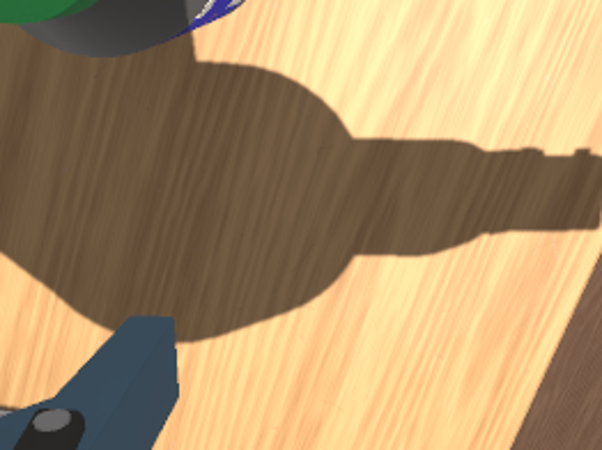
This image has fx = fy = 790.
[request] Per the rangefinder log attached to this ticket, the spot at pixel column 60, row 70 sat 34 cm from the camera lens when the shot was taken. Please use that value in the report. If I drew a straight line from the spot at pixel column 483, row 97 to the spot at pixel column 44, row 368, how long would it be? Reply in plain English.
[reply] The vector from the spot at pixel column 483, row 97 to the spot at pixel column 44, row 368 has a length of 24 cm.
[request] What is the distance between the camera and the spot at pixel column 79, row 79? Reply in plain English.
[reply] The camera sees the spot at pixel column 79, row 79 at a depth of 34 cm.
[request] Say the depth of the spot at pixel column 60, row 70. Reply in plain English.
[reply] The camera is separated from the spot at pixel column 60, row 70 by 34 cm.
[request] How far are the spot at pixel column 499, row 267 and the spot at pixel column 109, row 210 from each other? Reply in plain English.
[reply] In the real scene, the spot at pixel column 499, row 267 and the spot at pixel column 109, row 210 are separated by 17 cm, point to point.
